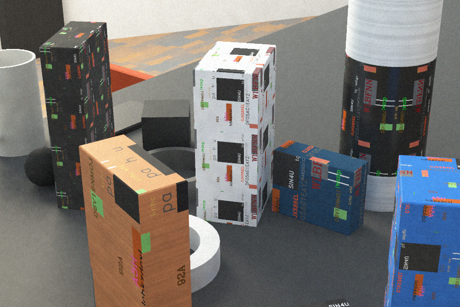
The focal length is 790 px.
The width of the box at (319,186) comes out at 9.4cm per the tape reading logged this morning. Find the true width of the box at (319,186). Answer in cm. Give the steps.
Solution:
True size ≈ 9.4 cm (as stated)
So the width is 9.4 cm.
